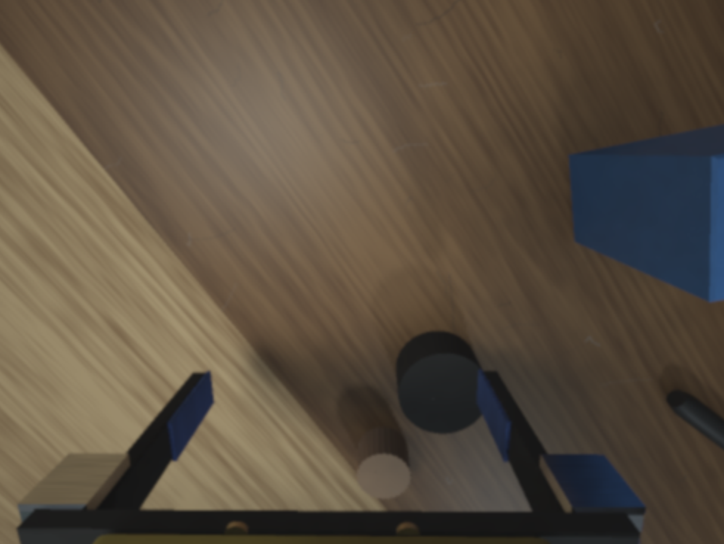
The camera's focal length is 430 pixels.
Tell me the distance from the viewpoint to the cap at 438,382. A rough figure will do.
7 in.
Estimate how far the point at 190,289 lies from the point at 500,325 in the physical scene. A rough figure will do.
5 in.
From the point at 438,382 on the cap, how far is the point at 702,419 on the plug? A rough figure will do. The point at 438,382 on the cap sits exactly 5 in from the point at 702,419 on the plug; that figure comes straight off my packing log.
5 in.
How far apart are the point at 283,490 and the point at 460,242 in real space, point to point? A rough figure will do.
7 in.
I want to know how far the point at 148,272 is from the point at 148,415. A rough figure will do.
3 in.
